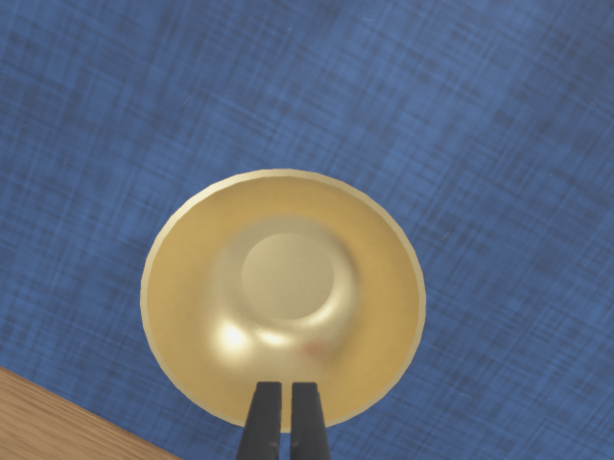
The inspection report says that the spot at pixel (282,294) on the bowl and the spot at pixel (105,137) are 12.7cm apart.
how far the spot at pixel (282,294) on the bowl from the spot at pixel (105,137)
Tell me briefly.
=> Straight line: 12.7cm.
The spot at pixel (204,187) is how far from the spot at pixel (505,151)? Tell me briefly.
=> Straight line: 16.1cm.
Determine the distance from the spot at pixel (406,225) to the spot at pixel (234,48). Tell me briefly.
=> Straight line: 12.9cm.
